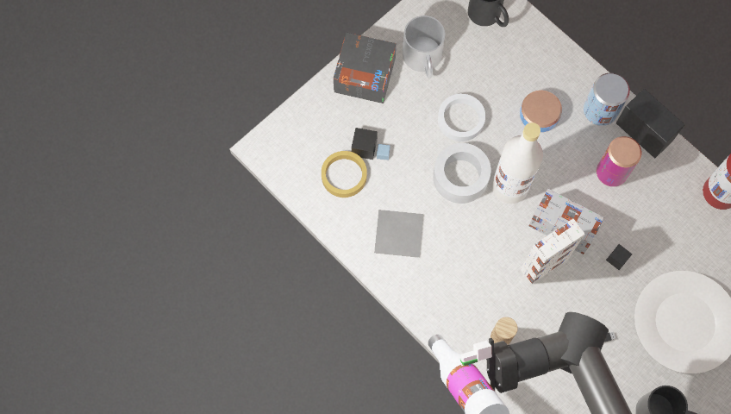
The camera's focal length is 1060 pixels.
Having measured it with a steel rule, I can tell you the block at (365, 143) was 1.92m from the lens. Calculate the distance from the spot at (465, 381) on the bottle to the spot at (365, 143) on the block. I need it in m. 0.56
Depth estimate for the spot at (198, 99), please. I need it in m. 2.7
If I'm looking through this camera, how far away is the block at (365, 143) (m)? 1.92
